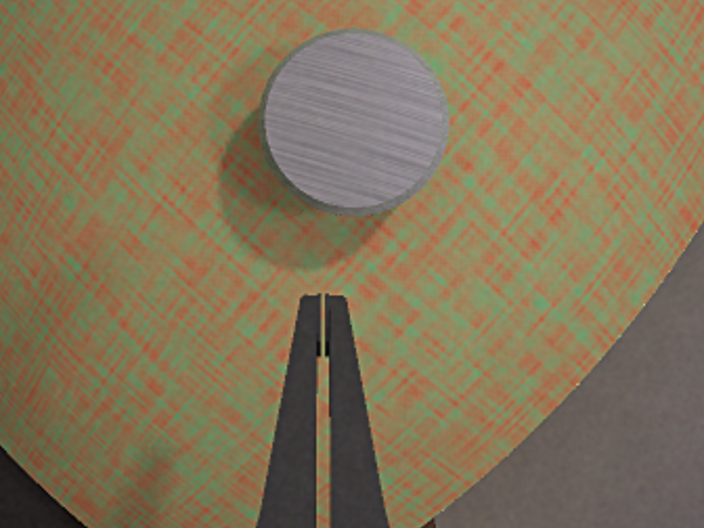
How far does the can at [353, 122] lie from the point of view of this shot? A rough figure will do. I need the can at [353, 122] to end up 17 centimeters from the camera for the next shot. 19 centimeters
